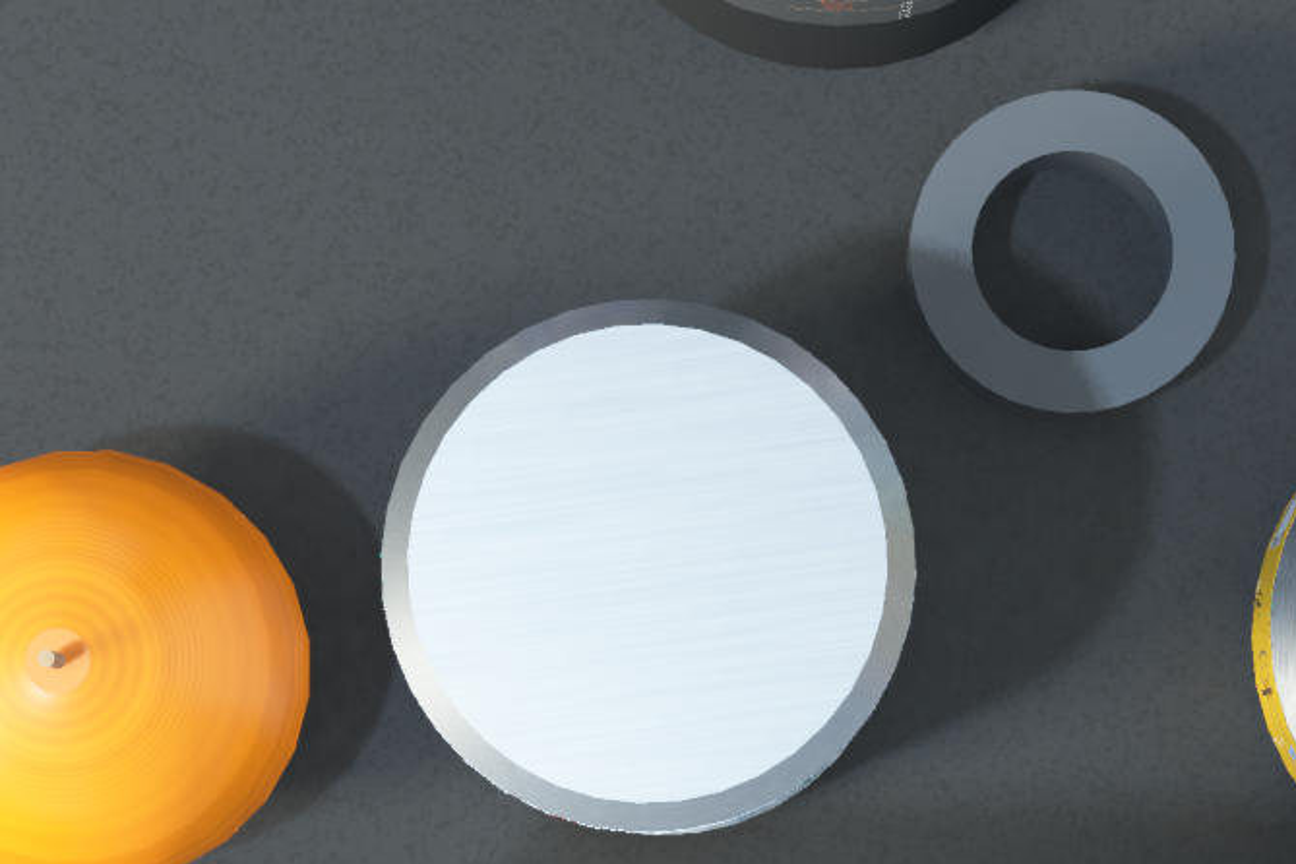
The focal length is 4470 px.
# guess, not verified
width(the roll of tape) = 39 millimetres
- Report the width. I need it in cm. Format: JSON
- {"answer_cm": 5.3}
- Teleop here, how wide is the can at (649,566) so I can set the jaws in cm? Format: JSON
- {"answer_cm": 7.3}
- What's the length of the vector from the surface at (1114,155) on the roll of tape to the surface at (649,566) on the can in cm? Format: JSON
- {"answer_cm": 13.6}
